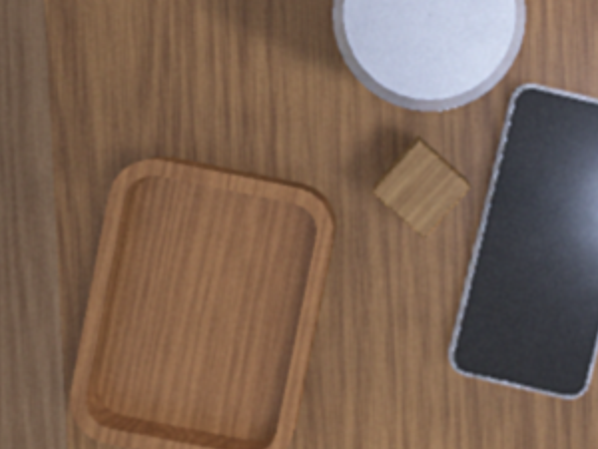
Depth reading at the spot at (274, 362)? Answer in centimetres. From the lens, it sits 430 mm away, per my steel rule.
43 centimeters
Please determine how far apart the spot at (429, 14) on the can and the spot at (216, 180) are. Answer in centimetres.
Approx. 18.4 centimeters
